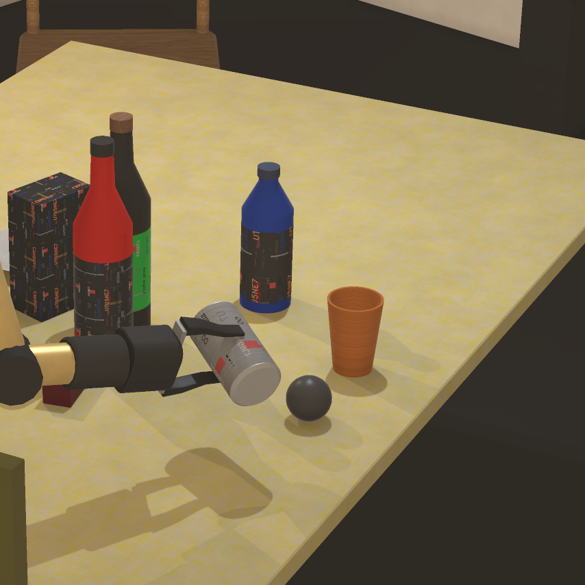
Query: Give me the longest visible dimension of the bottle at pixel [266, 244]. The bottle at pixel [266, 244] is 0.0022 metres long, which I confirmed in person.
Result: I think there's been a mix-up: it looks like 0.21 metres, not 0.0022 metres.
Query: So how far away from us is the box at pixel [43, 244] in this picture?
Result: approximately 3.01 metres
